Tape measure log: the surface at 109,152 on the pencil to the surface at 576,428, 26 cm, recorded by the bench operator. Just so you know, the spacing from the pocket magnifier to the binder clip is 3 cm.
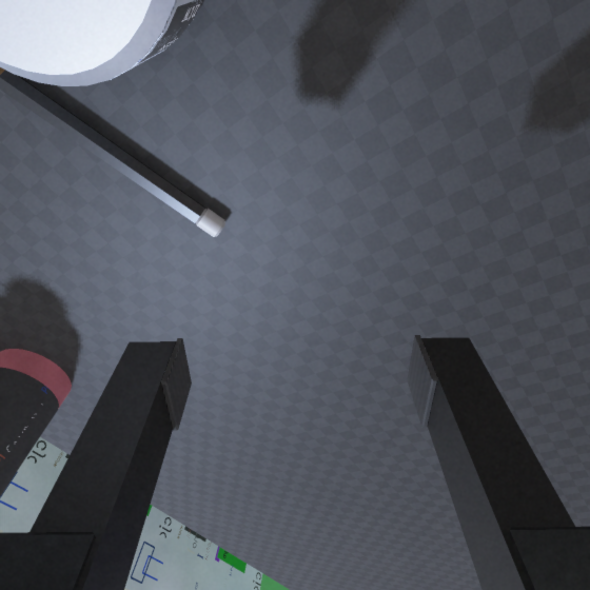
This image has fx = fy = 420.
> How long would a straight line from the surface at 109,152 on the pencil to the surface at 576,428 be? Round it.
26 cm
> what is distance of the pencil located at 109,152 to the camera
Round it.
That's 15 cm.
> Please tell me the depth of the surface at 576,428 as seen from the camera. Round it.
The depth is 23 cm.
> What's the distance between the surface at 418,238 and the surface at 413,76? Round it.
6 cm
